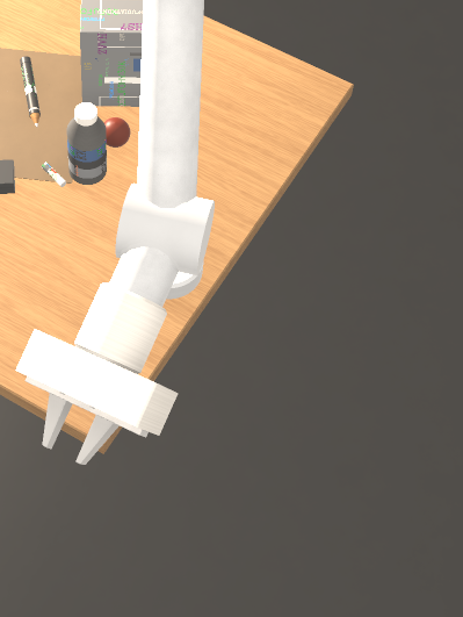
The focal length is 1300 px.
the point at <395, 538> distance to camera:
225 cm
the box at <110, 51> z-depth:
179 cm
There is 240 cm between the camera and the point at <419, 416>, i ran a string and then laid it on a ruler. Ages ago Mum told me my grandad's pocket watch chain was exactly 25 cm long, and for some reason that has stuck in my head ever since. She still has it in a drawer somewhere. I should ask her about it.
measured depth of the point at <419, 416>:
240 cm
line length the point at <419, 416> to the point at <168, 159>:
130 cm
